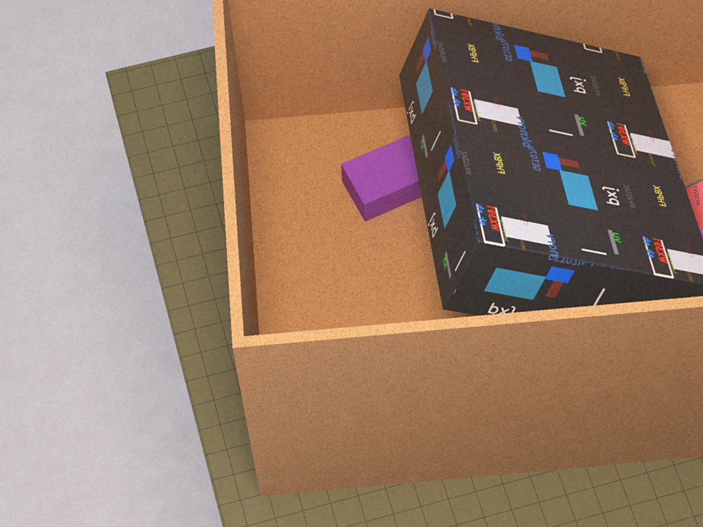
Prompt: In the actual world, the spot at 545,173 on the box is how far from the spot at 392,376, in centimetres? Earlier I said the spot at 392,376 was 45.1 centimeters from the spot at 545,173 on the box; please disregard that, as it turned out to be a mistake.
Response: 16.8 centimeters

